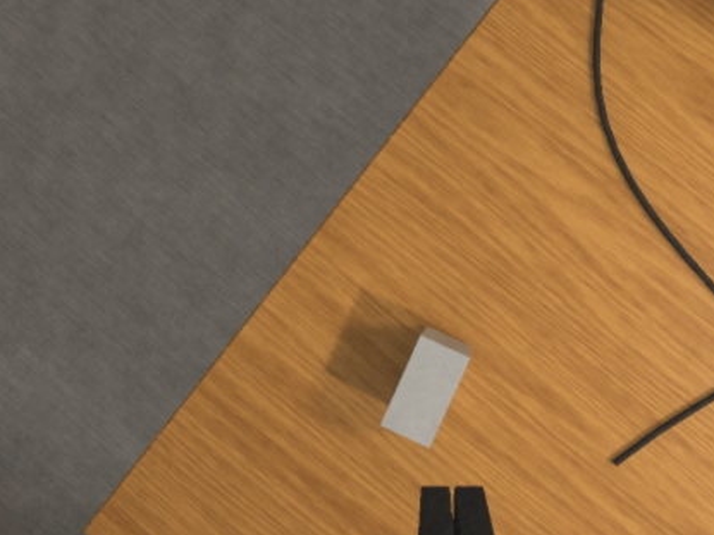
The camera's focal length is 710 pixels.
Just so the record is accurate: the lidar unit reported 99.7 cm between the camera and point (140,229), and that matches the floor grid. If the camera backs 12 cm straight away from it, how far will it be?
111.7 cm

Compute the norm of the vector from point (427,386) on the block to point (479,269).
approximately 7.1 cm

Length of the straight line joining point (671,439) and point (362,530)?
approximately 17 cm

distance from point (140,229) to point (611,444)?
approximately 78.2 cm

